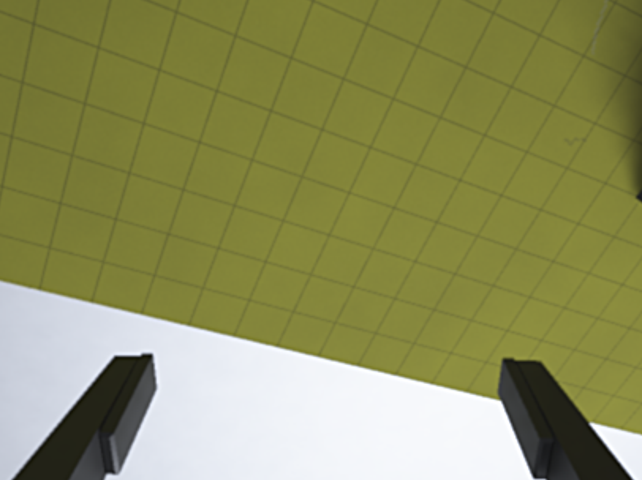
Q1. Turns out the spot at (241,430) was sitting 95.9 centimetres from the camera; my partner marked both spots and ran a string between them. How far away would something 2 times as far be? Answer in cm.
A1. 191.8

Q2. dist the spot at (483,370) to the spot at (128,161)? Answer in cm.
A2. 10.6

